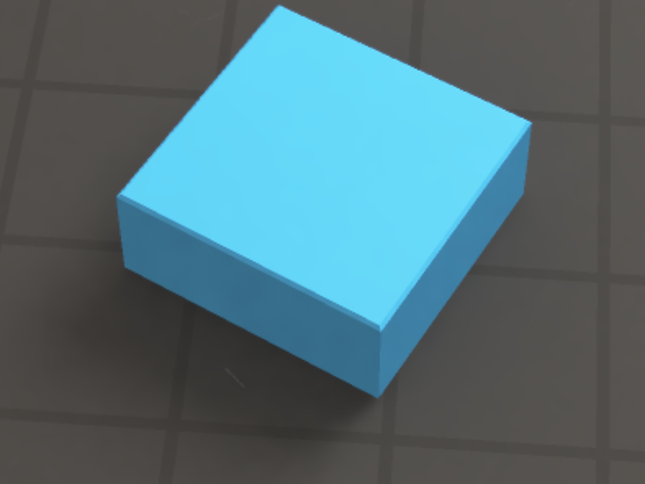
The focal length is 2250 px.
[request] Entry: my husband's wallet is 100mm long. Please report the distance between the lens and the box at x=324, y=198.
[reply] 471mm
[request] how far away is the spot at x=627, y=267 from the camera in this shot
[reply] 494mm
